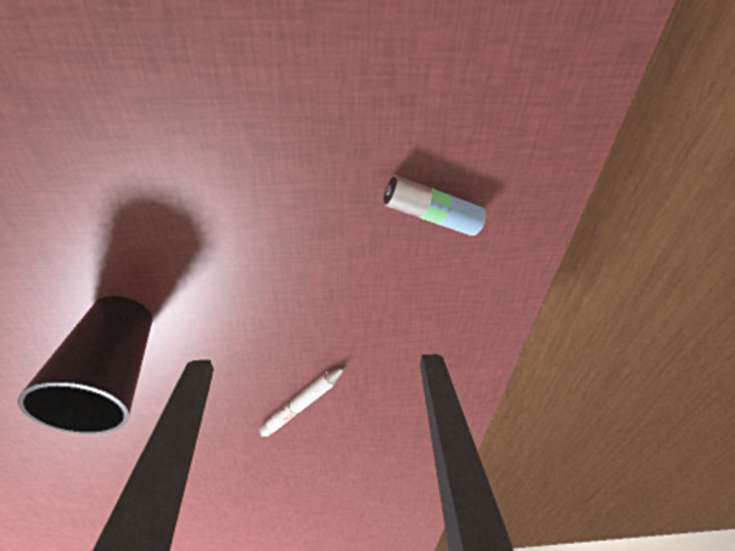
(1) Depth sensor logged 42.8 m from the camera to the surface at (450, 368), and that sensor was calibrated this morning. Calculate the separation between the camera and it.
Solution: About 42.8 cm, going by the photo. Is 42.8 m a typo?
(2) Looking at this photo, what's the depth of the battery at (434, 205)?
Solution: 26.9 cm
